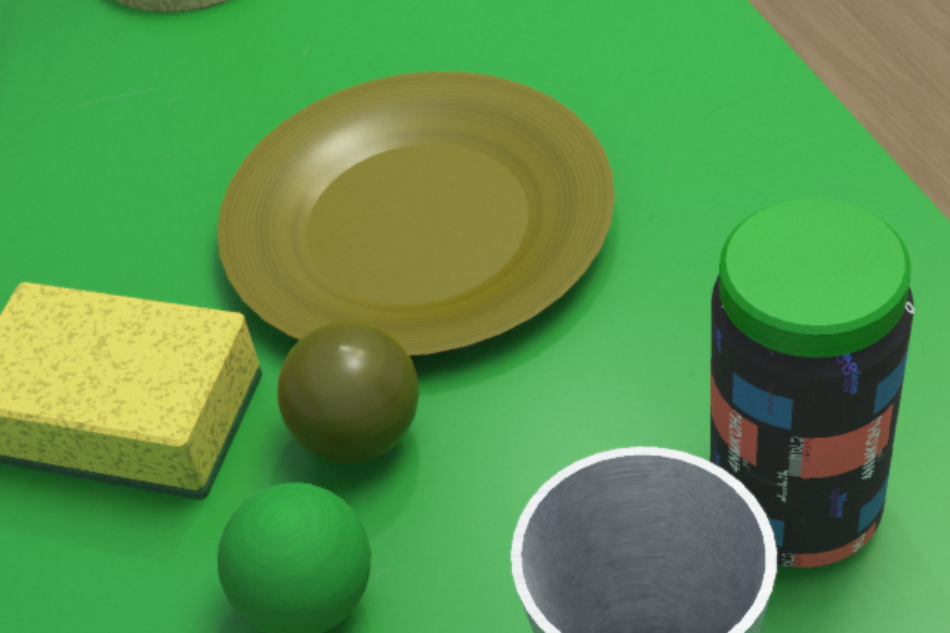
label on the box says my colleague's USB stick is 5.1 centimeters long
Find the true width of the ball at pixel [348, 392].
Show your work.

Depth ≈ 62.1 cm
Edges: (278, 391), (418, 391)
Size in the image = 418 − 278 = 140 px
Focal length ≈ 1590 px
Actual size = depth × size in the image / focal length = 62.1 × 140 / 1590 = 5.5 cm
